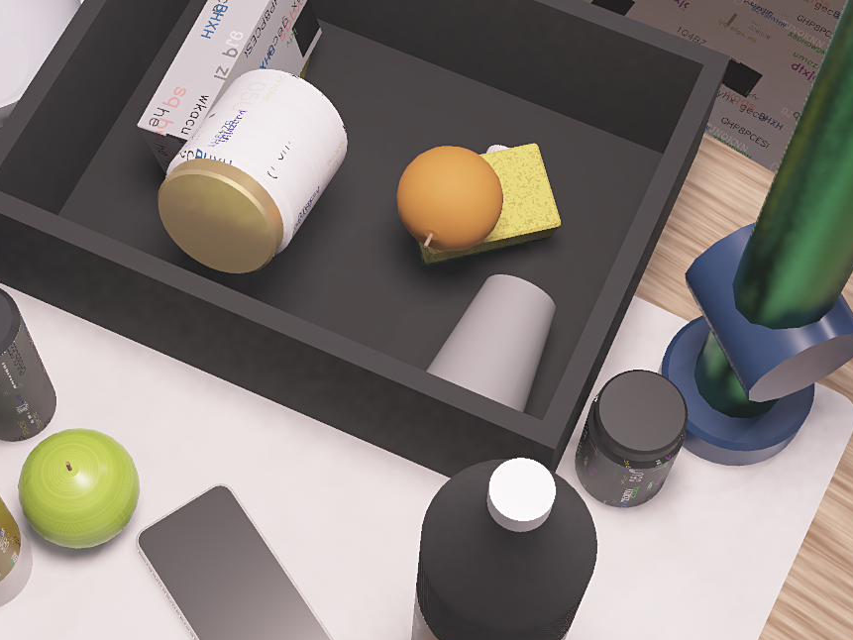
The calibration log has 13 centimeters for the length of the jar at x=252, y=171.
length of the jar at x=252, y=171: 13 centimeters.
